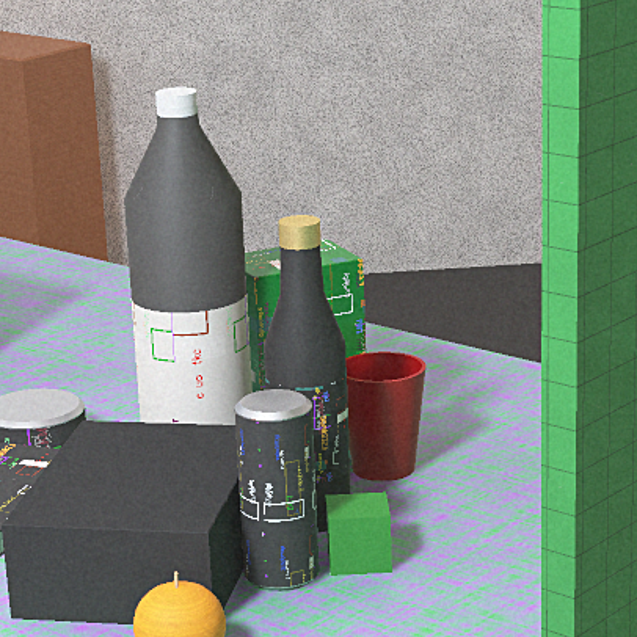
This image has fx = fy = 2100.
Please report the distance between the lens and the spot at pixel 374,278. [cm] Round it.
430
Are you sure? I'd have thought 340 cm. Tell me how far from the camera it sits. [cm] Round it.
430
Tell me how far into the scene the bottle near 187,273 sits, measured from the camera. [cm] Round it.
155
